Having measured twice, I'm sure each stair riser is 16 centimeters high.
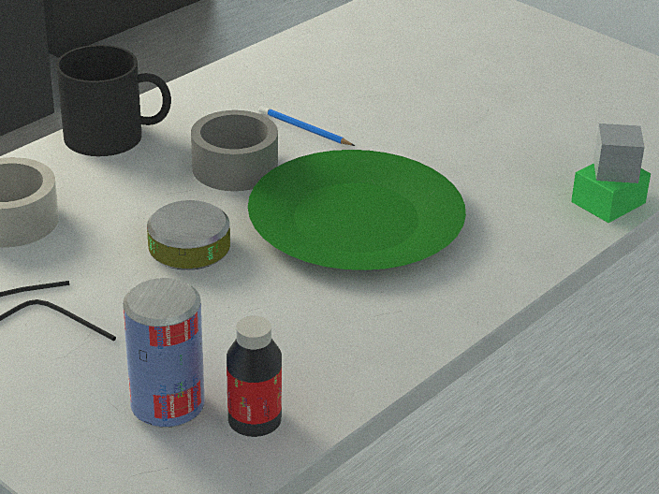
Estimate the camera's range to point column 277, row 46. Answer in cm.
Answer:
186 centimeters
